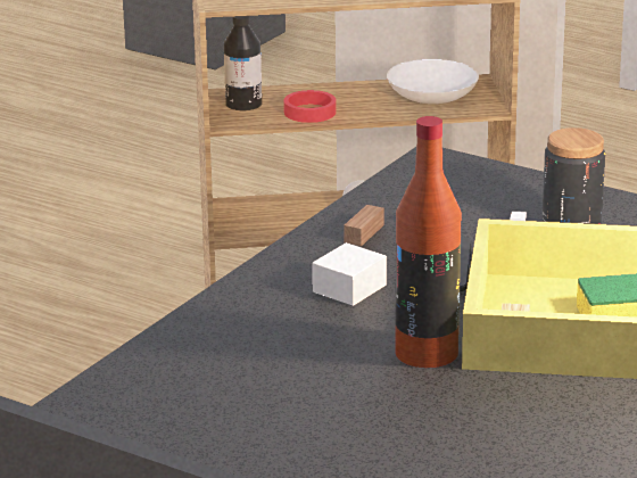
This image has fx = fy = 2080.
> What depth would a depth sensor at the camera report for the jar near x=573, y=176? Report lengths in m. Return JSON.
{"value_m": 2.73}
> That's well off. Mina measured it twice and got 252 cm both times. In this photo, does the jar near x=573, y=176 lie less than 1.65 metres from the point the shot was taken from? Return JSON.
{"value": false}
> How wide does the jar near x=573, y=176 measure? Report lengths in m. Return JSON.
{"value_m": 0.07}
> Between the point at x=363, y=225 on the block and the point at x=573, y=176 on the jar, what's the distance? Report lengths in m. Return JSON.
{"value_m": 0.26}
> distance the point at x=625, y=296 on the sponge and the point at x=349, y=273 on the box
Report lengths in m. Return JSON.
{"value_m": 0.32}
